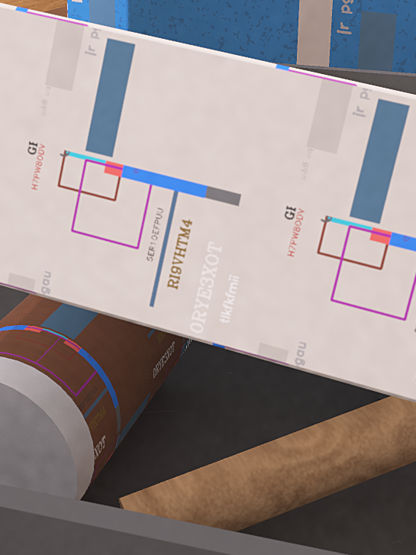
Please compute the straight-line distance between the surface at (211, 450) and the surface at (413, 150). 25.6 centimetres
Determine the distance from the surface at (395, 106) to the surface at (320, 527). 22.6 centimetres
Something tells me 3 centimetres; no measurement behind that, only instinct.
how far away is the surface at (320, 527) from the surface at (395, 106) 22.6 centimetres
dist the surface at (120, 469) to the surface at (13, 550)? 21.5 centimetres
